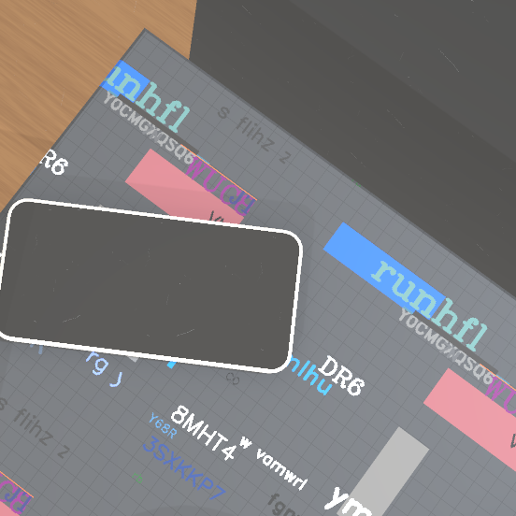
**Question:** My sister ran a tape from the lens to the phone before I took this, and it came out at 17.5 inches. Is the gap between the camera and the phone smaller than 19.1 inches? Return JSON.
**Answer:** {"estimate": true}

